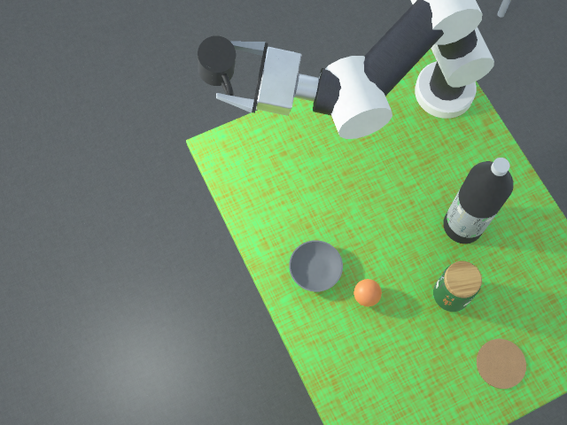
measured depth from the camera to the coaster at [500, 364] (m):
1.53
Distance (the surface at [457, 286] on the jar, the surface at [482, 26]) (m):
1.77
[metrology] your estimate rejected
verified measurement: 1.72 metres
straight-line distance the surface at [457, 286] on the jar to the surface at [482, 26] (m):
1.72
